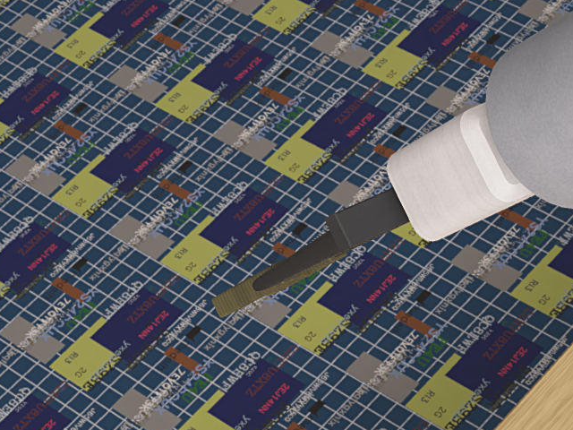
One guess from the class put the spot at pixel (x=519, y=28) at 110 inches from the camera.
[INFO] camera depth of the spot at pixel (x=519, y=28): 87.1 inches
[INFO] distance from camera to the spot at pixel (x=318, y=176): 83.3 inches
